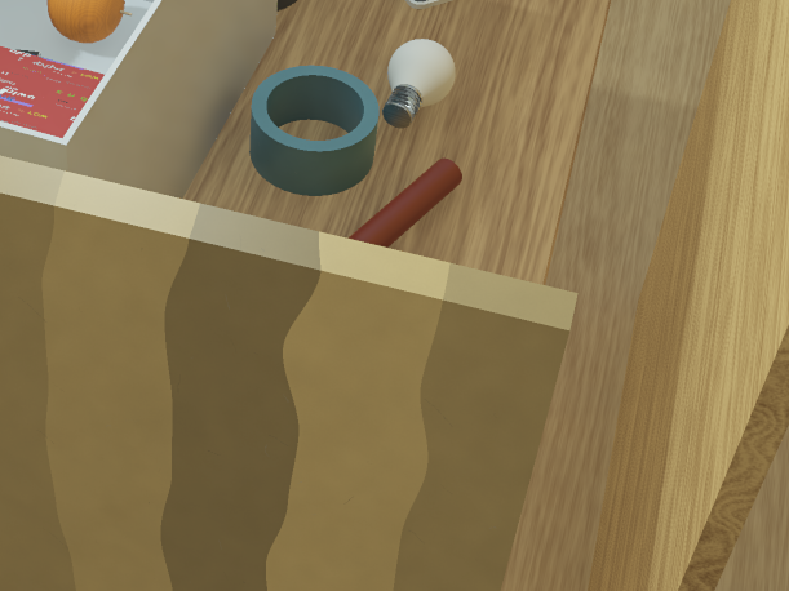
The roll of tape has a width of 10 cm.
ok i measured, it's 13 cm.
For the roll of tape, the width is 13 cm.
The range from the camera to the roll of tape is 175 cm.
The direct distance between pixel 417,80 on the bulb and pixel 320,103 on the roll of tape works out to 11 cm.
